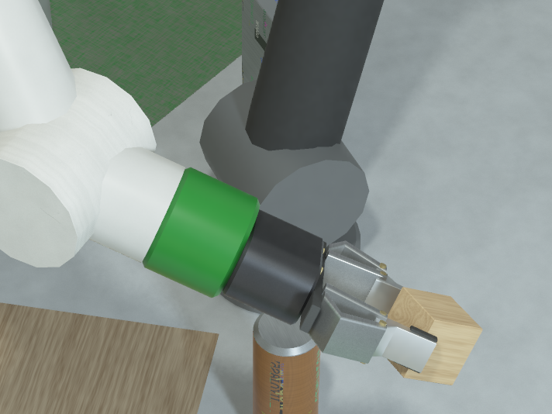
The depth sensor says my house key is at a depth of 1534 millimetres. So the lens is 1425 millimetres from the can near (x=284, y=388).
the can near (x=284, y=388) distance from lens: 1425 millimetres.
